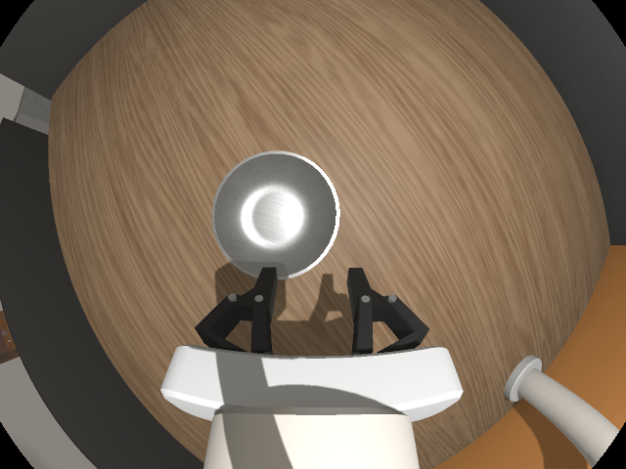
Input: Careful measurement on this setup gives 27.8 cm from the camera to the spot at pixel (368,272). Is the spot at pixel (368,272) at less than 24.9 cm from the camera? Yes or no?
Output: no
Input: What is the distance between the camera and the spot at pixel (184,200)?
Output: 27.8 cm
